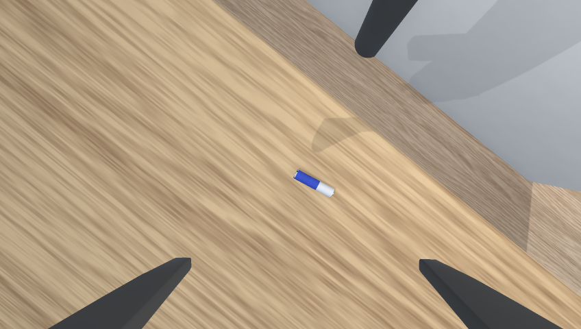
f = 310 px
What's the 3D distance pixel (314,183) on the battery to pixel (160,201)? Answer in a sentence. Taking depth into account, pixel (314,183) on the battery and pixel (160,201) are 172 millimeters apart.
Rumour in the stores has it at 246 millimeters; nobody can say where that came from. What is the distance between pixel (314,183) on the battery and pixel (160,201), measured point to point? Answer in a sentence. Measured point to point, pixel (314,183) on the battery and pixel (160,201) are 172 millimeters apart.
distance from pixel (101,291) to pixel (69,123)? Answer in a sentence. The direct distance between pixel (101,291) and pixel (69,123) works out to 195 millimeters.
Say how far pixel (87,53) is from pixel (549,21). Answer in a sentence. Measured in 3D, the distance from pixel (87,53) to pixel (549,21) is 593 millimeters.
